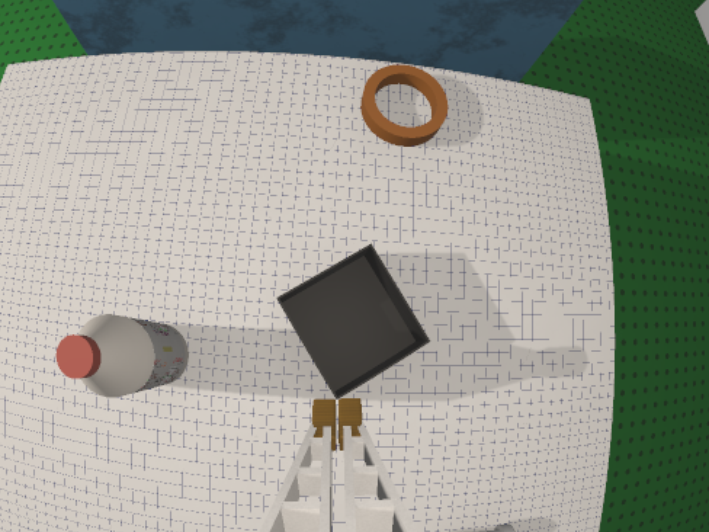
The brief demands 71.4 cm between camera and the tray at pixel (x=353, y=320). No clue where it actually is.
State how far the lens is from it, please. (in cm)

46.9 cm

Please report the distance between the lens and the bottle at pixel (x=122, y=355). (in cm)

29.1 cm

